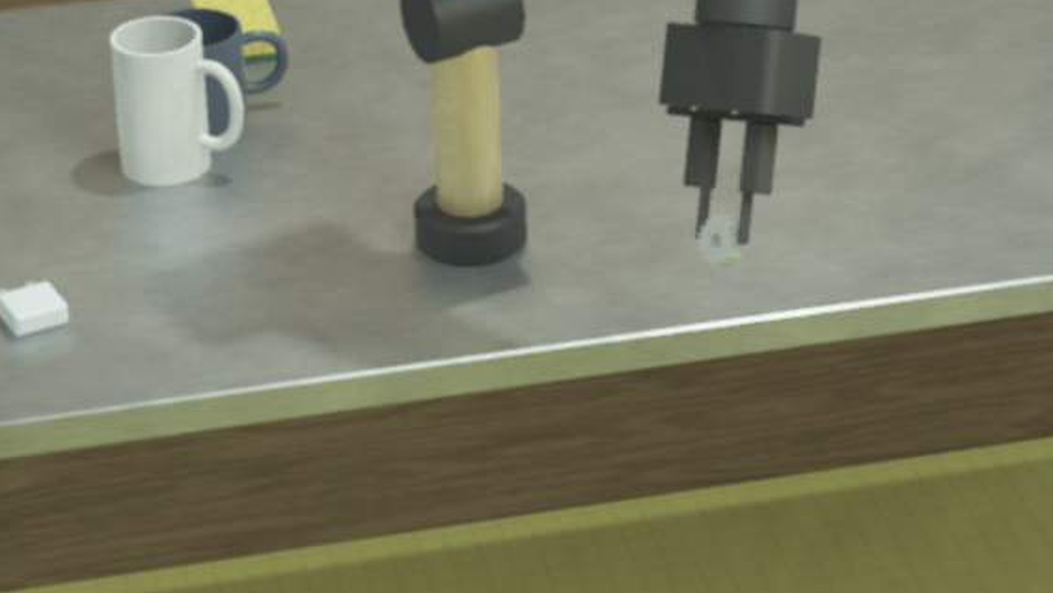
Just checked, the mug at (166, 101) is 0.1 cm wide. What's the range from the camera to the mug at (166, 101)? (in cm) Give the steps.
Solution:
0.1 cm can't be right, so I'll go by the picture.
True size ≈ 9.5 cm
Opposite edges: (116, 104), (238, 94)
Size in pixels = √((238 - 116)² + (104 - 94)²) = 122 px
Focal length ≈ 3720 px
Distance = focal length · true size / size in pixels = 3720 · 9.5 / 122 = 289.7 cm
